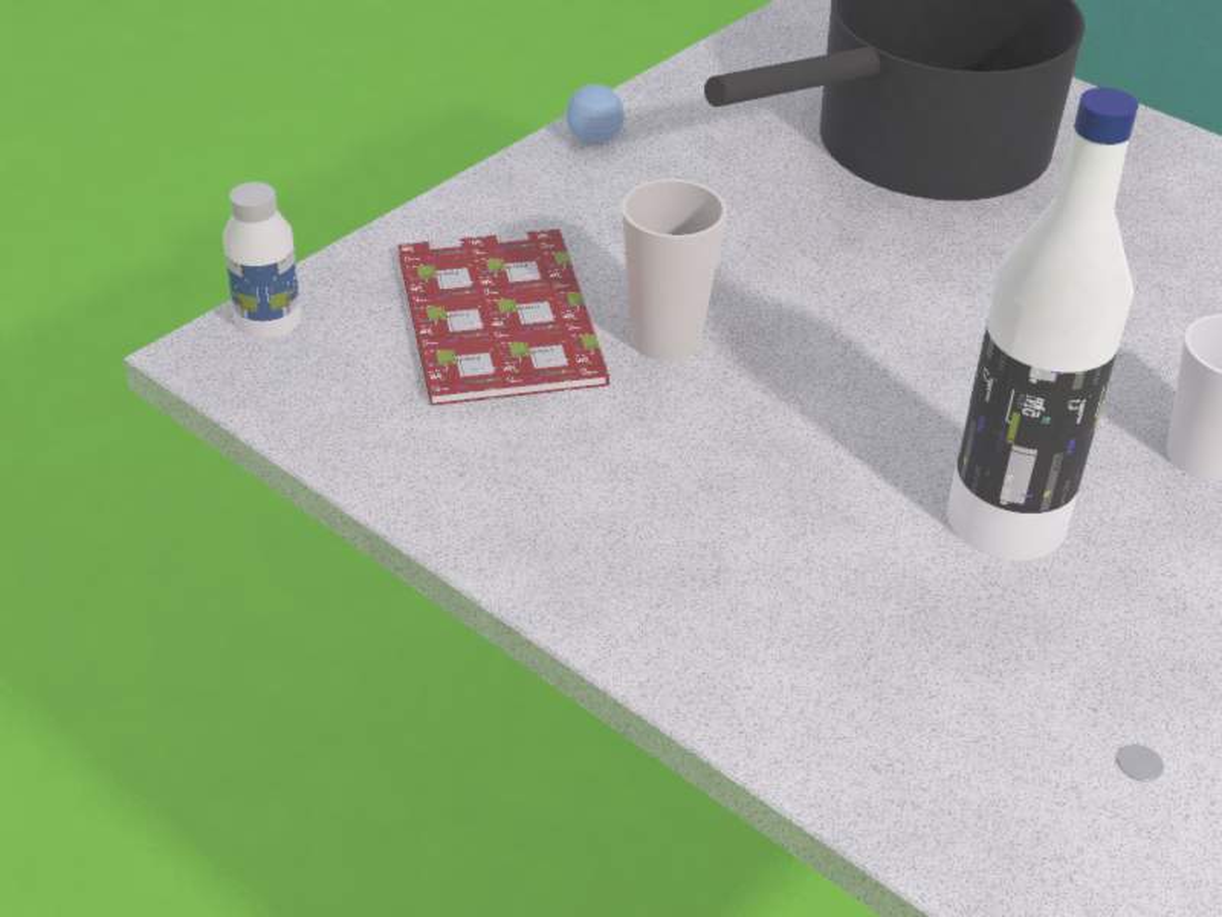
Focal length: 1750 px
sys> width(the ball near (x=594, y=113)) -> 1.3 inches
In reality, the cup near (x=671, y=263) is 1.7 inches wide.
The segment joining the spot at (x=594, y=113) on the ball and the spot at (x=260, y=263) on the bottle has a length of 9.9 inches.
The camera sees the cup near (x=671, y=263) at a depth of 33.3 inches.
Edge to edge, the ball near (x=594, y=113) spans 1.3 inches.
